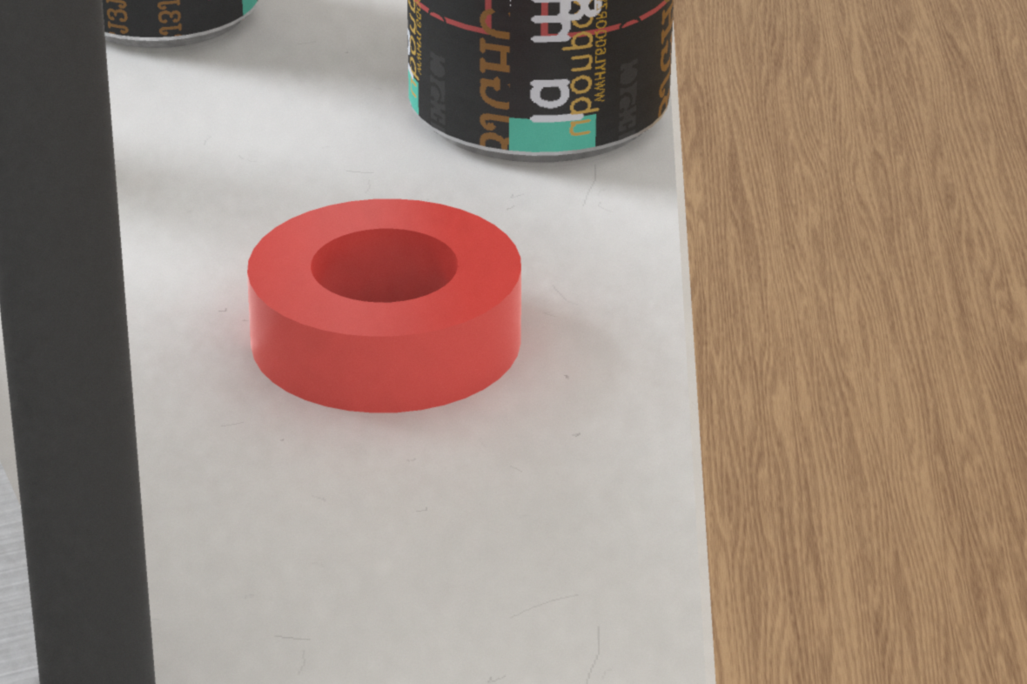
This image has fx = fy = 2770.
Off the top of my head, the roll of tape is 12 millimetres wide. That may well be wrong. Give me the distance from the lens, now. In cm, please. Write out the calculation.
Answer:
Actual size ≈ 5.8 cm
Edge pixels: (249, 305), (520, 305)
Size in pixels = 520 − 249 = 271 px
Distance from the camera = focal length × actual size / size in pixels = 2770 × 5.8 / 271 = 59.3 cm
